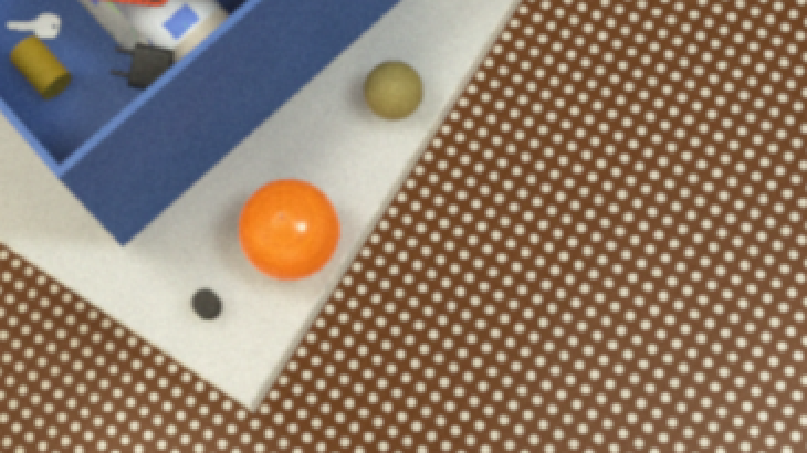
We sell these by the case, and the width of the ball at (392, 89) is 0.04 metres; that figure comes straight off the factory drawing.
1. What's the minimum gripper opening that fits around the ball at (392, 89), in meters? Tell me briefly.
0.04 metres
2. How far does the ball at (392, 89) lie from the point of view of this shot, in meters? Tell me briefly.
That's 1.37 metres.
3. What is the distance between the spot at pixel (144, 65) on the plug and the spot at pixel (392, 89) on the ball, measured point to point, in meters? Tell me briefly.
I get 0.17 metres.
